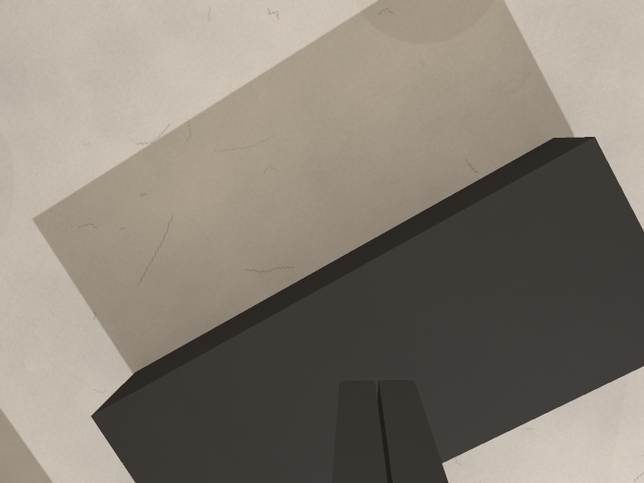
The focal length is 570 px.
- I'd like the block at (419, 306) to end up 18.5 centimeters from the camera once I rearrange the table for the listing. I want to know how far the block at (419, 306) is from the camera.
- 13.8 centimeters
